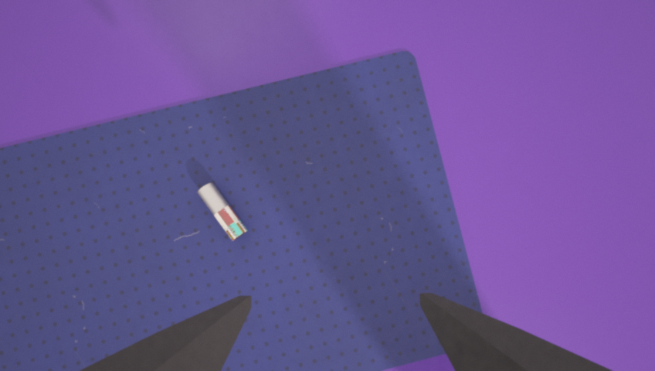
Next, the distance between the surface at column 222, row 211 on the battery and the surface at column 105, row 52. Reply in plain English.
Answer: About 176 mm.
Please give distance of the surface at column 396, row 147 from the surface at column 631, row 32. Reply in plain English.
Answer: They're about 237 mm apart.
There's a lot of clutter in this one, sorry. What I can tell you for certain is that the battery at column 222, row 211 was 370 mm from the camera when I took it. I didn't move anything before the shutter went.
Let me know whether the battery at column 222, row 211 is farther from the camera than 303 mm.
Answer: yes
